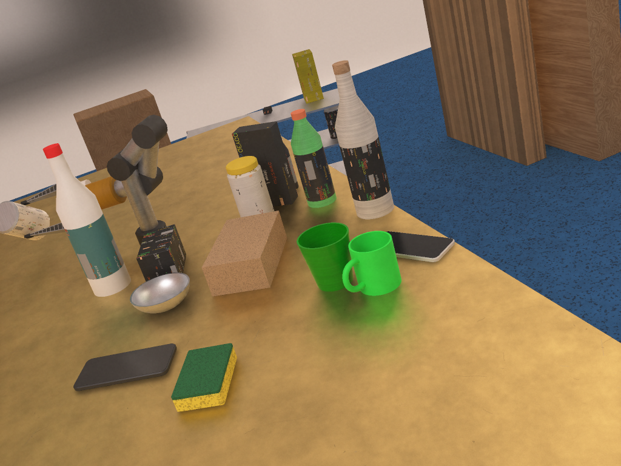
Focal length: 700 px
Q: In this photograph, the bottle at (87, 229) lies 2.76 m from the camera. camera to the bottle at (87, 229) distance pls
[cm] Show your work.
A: Depth ≈ 276.0 cm, as given
So the depth is 276.0 cm.
